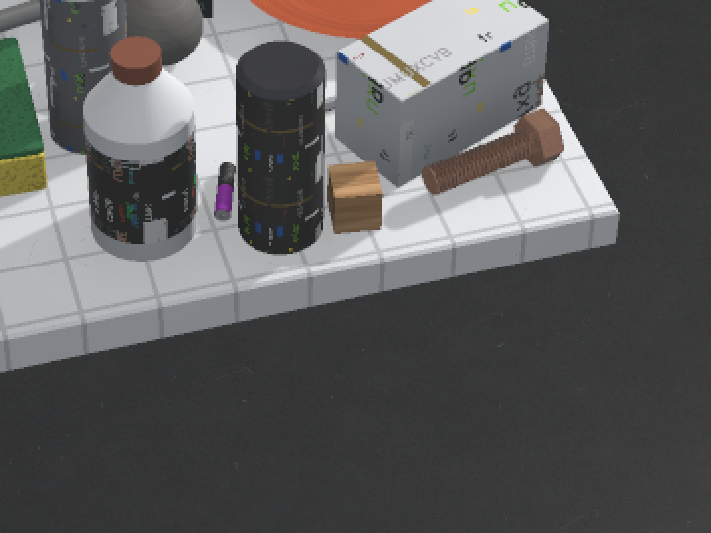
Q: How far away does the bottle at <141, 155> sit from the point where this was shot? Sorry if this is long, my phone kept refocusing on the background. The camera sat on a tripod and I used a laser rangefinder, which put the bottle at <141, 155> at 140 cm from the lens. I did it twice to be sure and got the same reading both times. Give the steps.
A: Depth = 140.0 cm (as stated)
There's nothing to calculate: the depth is 140.0 cm.
